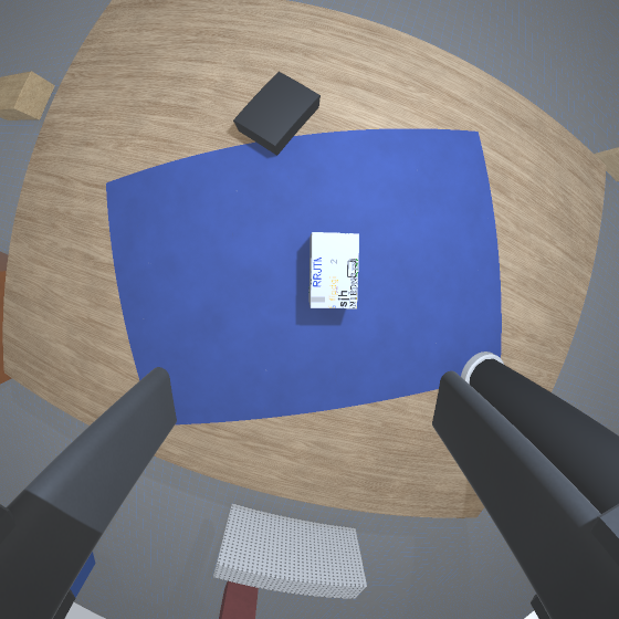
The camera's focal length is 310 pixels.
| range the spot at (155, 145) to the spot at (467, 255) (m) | 0.55 |
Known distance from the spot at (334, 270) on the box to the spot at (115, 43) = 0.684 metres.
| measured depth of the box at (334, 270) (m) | 0.414 |
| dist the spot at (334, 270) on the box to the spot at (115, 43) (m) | 0.684 |
